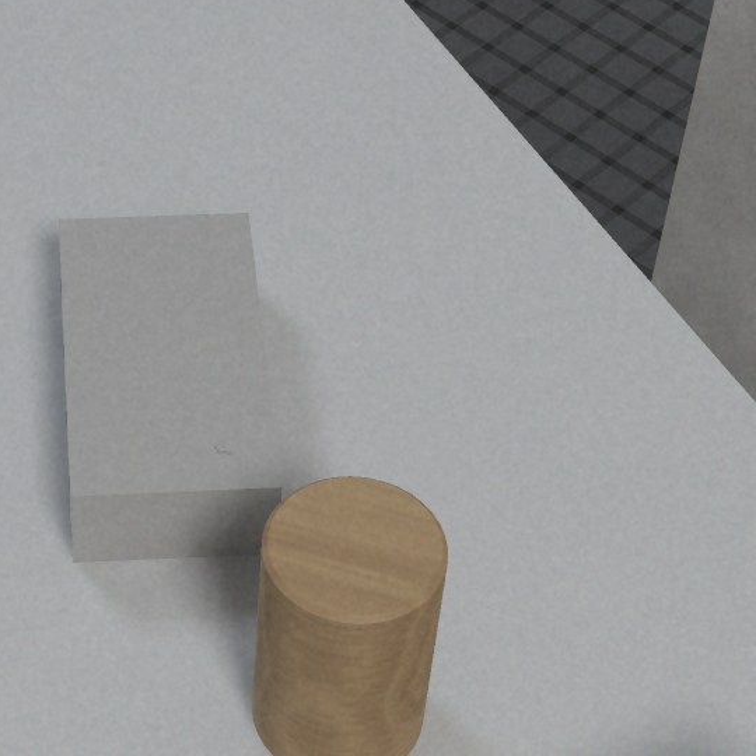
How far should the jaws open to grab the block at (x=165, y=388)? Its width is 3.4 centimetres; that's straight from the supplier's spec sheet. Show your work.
True span = 3.4 cm (your figure)
There's nothing to calculate: the width is 3.4 cm.
